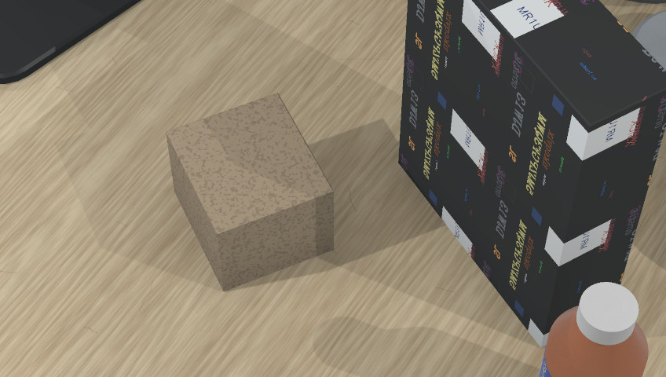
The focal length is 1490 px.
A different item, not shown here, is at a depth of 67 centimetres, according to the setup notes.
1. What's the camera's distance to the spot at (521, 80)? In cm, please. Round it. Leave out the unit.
77
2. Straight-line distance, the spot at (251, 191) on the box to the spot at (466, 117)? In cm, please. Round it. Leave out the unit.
14
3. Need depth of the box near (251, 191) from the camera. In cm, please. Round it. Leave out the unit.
89
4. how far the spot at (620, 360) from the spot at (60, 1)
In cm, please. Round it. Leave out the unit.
49
